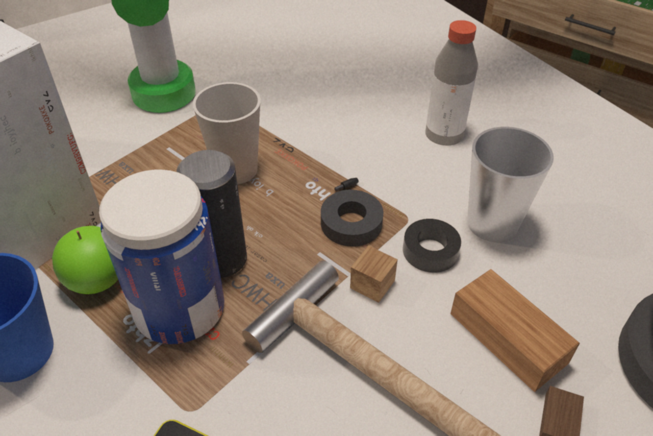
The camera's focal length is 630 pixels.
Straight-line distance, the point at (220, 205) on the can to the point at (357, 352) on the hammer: 181 mm.
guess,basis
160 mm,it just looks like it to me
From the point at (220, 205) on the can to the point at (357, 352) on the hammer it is 181 mm.
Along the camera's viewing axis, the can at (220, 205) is 576 mm out.
